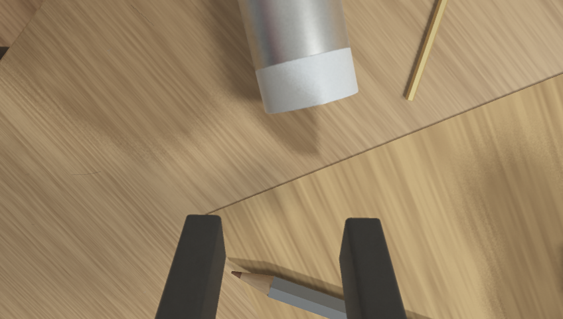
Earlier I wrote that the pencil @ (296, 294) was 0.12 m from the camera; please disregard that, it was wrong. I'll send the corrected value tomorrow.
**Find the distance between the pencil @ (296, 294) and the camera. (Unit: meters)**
The scene depth at the pencil @ (296, 294) is 0.155 m.

